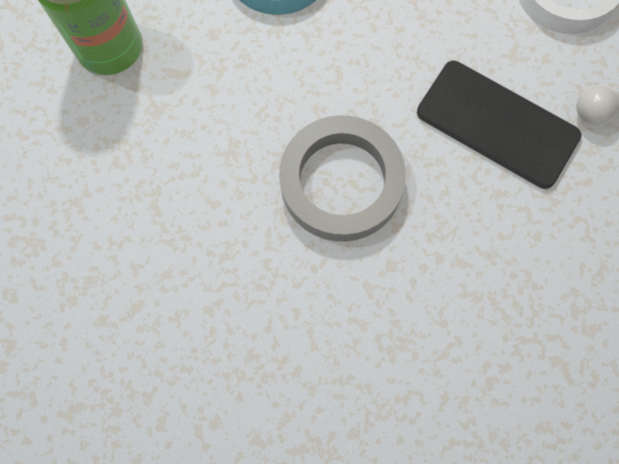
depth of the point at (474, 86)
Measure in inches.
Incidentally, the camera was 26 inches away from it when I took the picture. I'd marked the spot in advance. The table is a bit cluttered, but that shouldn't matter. 26
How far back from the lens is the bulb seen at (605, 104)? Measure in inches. 24.5
